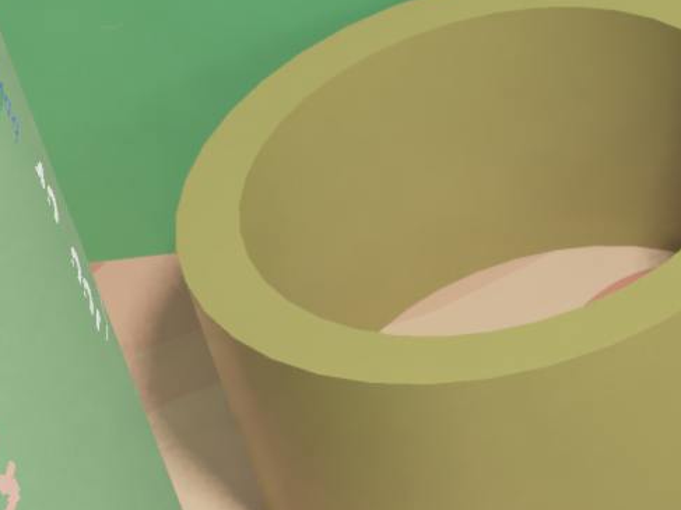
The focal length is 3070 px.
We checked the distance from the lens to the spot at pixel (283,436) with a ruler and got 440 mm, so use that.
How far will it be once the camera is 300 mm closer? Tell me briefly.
It works out to 140 mm.

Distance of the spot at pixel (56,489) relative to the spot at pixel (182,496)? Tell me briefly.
Straight line: 153 mm.

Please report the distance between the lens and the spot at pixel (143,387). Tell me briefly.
The camera is 507 mm from the spot at pixel (143,387).

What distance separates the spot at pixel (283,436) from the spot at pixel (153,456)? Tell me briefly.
Straight line: 82 mm.

